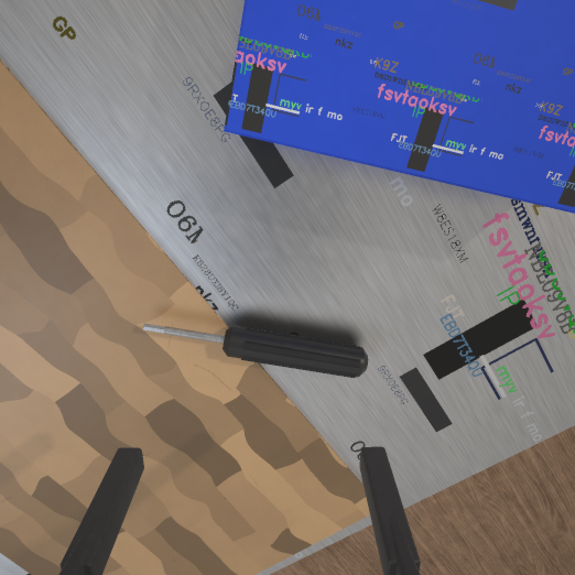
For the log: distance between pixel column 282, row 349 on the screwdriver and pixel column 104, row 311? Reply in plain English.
Around 9.2 centimetres, point to point.
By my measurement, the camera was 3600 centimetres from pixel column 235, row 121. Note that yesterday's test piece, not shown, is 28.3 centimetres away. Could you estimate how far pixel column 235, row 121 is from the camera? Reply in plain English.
I think there's been a mix-up: it looks like 13.6 centimetres, not 3600 centimetres.
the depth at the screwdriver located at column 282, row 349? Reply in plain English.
20.8 centimetres, roughly.
